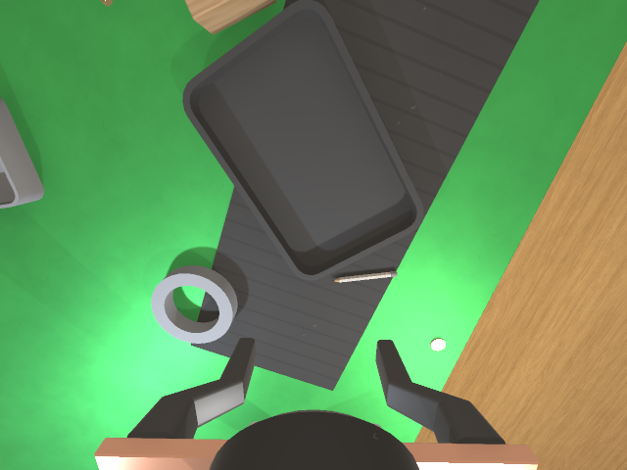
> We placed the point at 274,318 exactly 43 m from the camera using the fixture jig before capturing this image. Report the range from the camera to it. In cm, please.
I think there's been a mix-up: it looks like 43.4 centimetres, not 43 m.
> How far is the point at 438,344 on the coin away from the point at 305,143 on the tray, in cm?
34.2 centimetres
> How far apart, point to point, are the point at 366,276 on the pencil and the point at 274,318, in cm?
14.9 centimetres
